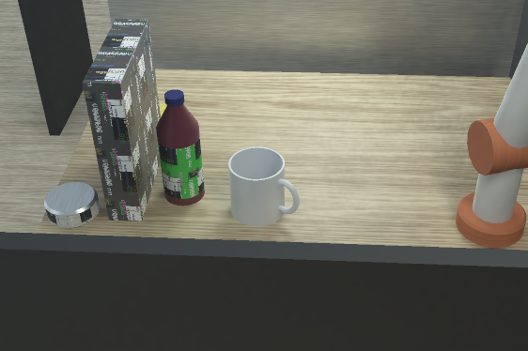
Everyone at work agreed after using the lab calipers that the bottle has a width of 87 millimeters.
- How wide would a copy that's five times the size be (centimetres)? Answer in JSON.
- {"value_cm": 43.5}
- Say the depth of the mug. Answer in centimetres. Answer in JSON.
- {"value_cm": 154.9}
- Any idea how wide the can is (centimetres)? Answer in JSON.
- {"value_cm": 10.8}
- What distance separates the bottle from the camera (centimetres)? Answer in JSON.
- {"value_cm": 156.9}
